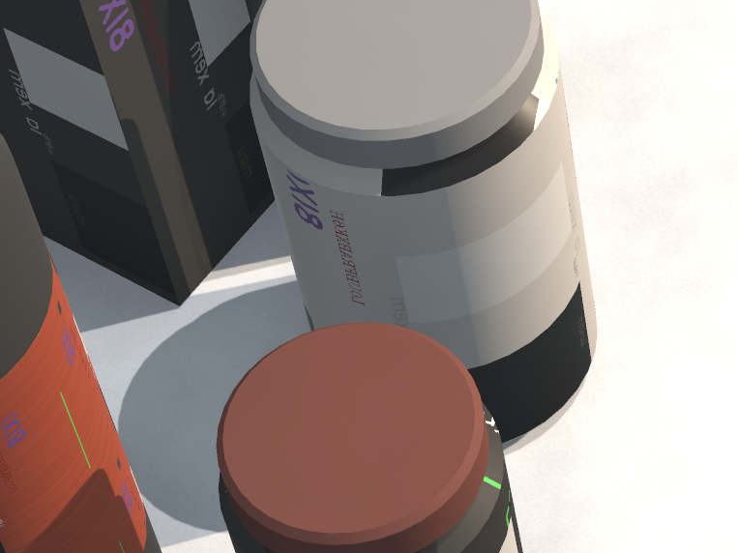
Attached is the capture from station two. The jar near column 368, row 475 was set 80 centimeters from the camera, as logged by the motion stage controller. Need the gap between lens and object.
80 centimeters
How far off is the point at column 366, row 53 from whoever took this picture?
86 centimeters
